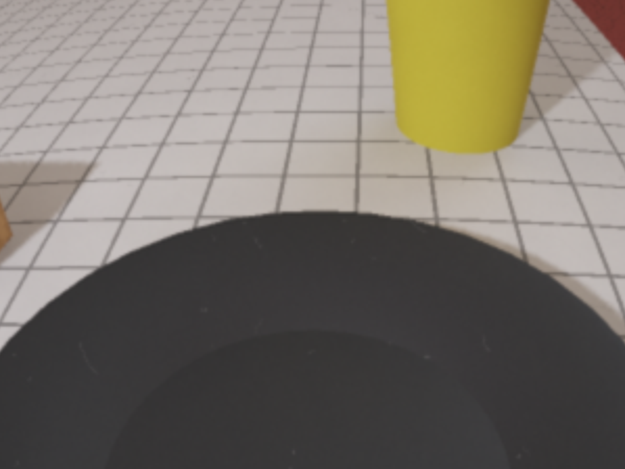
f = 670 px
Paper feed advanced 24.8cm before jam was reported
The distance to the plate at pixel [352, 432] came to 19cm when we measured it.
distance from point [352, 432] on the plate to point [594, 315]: 8.6cm.
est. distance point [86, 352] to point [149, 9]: 43.7cm.
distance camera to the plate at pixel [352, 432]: 19cm.
